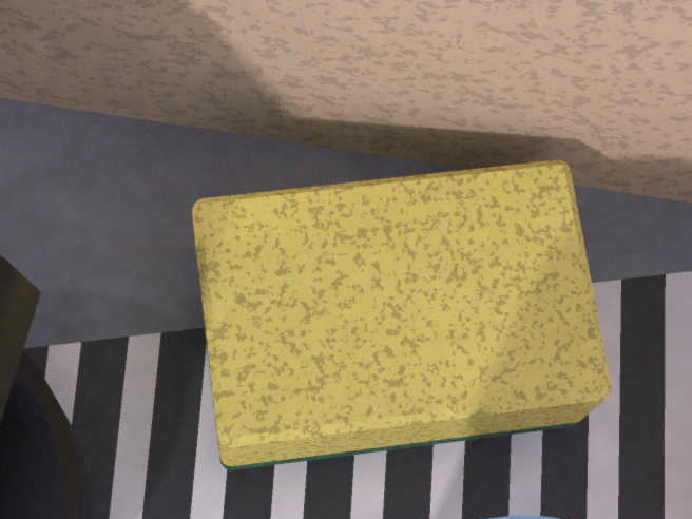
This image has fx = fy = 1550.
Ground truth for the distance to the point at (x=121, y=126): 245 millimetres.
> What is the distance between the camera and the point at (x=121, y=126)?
245 millimetres.
